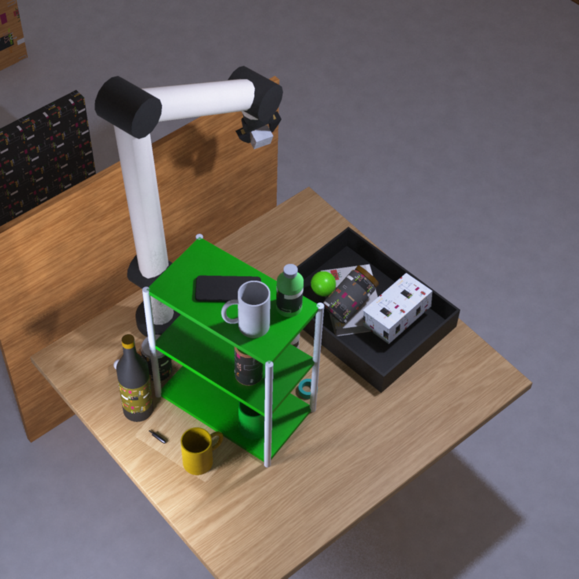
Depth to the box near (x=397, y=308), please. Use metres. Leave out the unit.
3.02
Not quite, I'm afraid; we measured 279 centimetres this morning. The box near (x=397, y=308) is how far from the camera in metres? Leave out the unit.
2.79
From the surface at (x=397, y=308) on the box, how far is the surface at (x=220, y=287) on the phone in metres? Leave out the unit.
0.55
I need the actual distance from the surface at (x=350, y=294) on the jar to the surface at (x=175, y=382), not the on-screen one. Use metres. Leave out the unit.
0.46
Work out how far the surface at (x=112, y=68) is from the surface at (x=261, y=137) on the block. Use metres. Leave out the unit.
1.68
